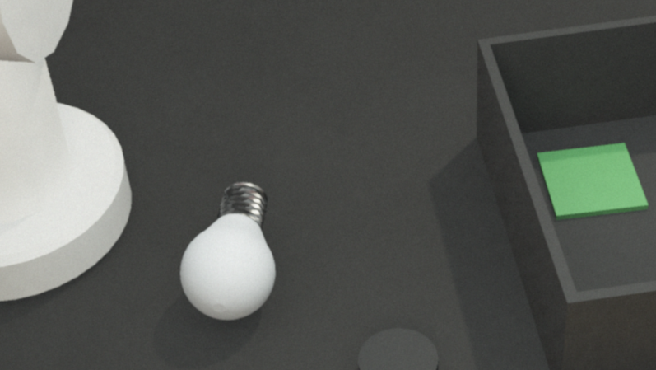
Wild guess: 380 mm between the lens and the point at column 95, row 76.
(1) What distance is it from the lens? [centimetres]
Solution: ~89.8 cm.
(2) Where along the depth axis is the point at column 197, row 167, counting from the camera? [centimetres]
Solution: ~82.9 cm.
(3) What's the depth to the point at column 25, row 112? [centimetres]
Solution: ~71.9 cm.
